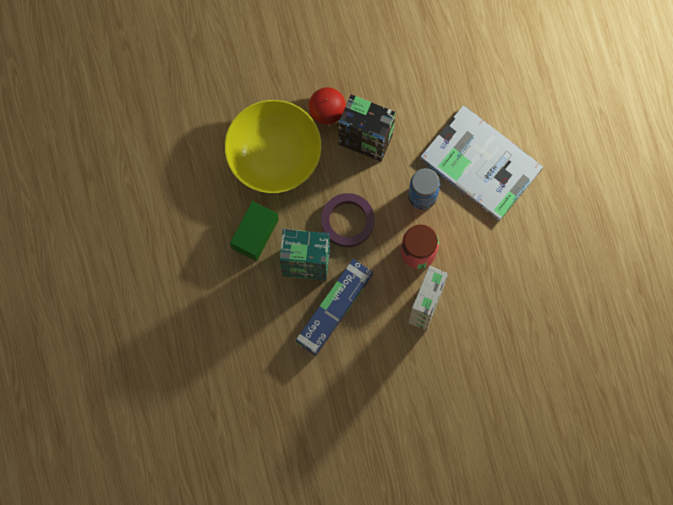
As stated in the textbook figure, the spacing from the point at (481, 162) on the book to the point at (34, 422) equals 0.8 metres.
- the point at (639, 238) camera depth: 2.6 metres
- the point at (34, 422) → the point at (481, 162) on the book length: 0.8 metres
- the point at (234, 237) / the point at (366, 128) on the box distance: 0.3 metres
